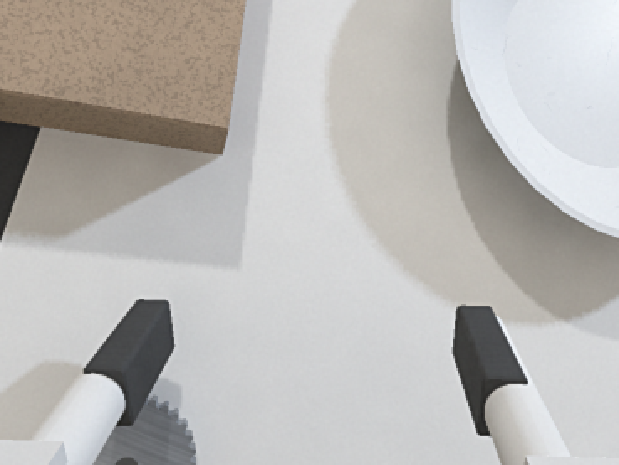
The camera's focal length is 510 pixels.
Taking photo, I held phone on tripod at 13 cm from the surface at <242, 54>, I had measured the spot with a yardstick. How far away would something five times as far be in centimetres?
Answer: That comes to 65 cm.
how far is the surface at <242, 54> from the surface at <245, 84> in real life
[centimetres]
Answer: 0.8 cm
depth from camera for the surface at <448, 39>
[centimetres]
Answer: That's 14.6 cm.
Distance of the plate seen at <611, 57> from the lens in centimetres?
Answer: 15.6 cm.
